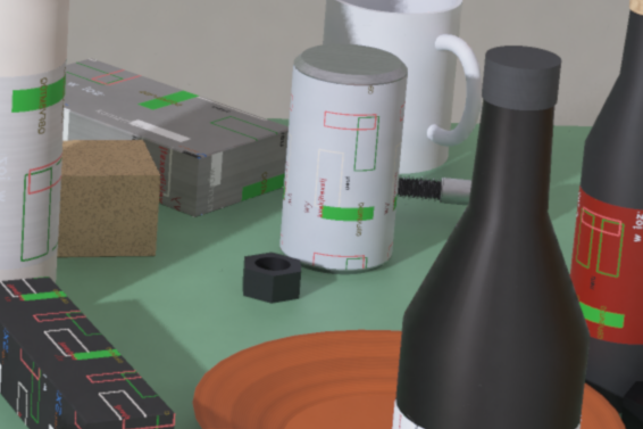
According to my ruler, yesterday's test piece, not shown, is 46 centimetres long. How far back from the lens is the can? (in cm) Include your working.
True size ≈ 13.3 cm
Edge pixels: (333, 273), (352, 44)
Size in the image = √((352 − 333)² + (273 − 44)²) = 230 px
Focal length ≈ 3130 px
Distance = focal length × true size / size in the image = 3130 × 13.3 / 230 = 181.0 cm
